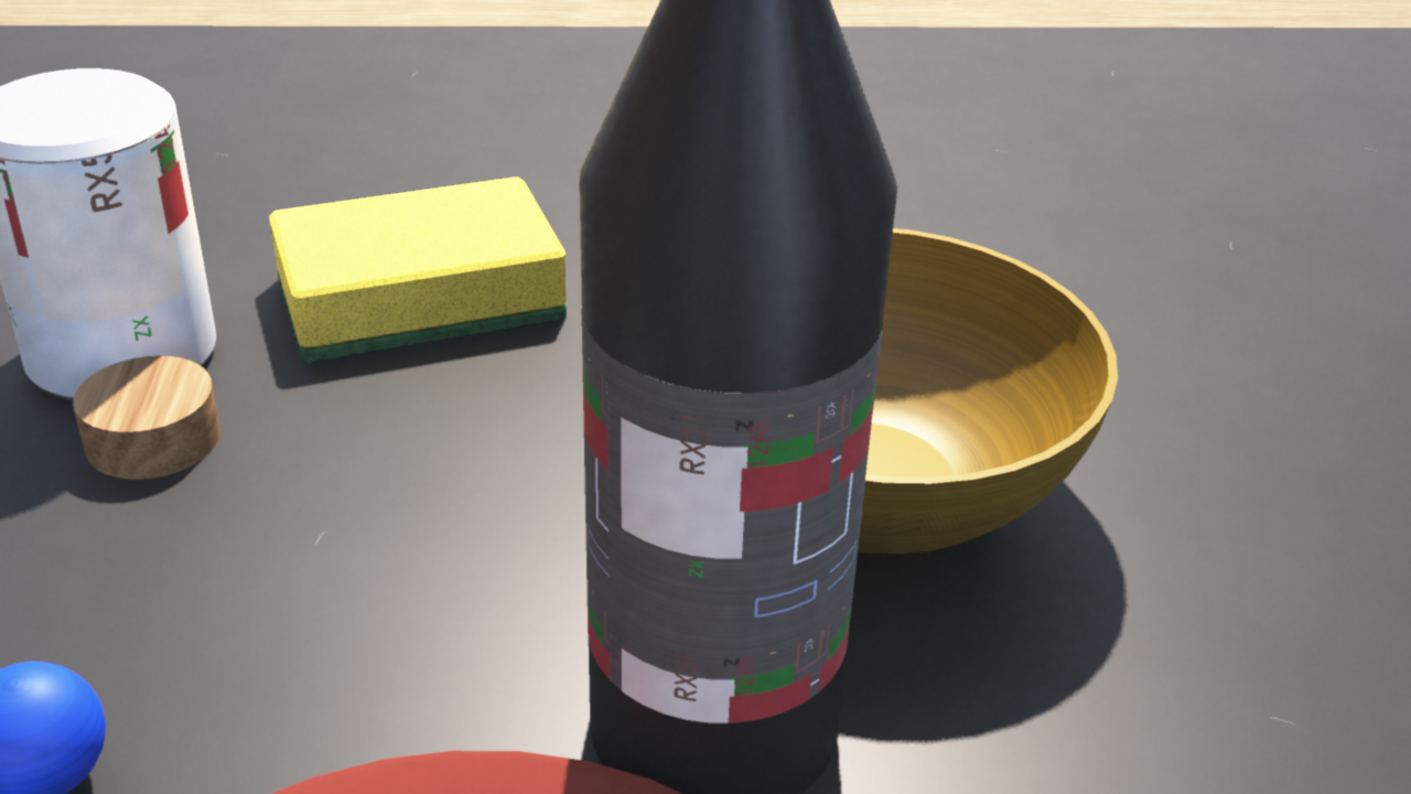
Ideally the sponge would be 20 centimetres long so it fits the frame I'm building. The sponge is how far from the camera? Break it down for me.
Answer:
True size ≈ 11.4 cm
Endpoints: (281, 288), (558, 242)
Size in the image = √((558 - 281)² + (288 - 242)²) = 281 px
Focal length ≈ 1570 px
Depth = focal length · true size / size in the image = 1570 · 11.4 / 281 = 63.7 cm
